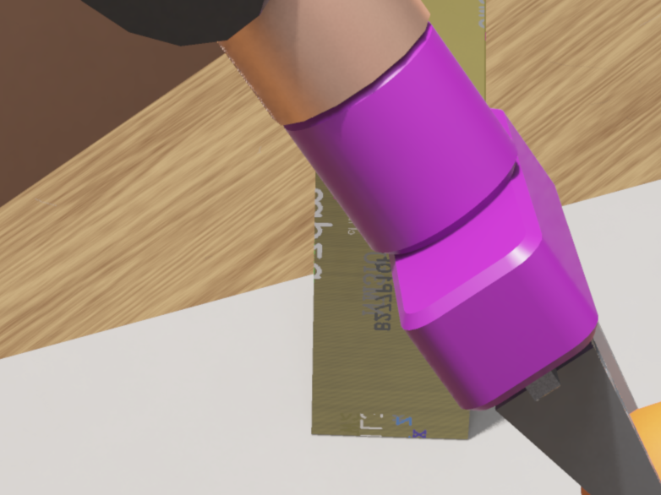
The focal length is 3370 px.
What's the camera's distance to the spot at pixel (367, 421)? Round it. Looks like 1.41 meters.
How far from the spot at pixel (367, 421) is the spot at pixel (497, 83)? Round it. About 0.23 meters.
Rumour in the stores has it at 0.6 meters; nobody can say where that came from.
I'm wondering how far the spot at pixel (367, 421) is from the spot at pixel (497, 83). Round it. My estimate is 0.23 meters.
